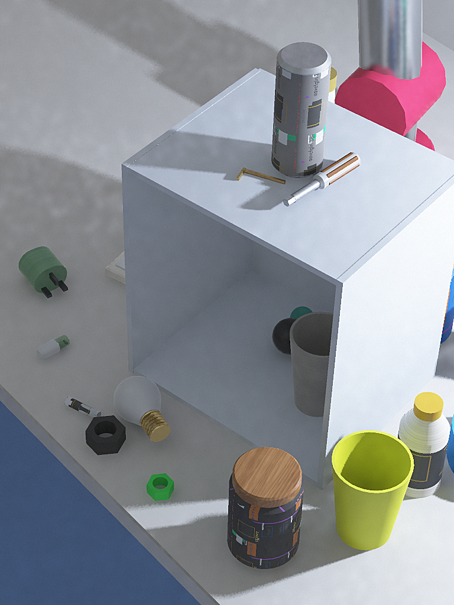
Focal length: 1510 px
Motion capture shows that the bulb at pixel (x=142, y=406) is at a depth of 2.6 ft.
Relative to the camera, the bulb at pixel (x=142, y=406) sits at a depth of 2.6 ft.
